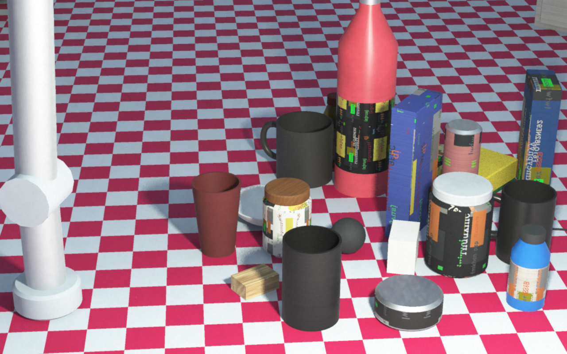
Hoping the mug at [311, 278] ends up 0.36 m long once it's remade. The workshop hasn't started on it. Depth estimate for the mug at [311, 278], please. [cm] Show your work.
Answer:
Real size ≈ 13.0 cm
Edges: (311, 331), (312, 225)
Apparent size = √((312 - 311)² + (331 - 225)²) = 106 px
Focal length ≈ 1060 px
Distance = focal length × real size / apparent size = 1060 × 13.0 / 106 = 130.0 cm
